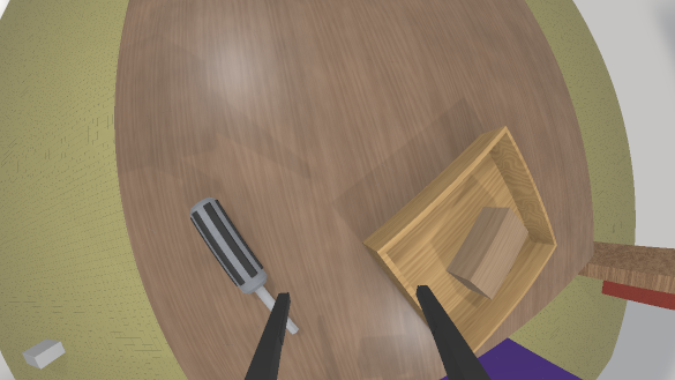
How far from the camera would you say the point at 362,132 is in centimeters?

21.2

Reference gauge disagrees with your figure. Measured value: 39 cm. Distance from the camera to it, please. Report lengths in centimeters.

39

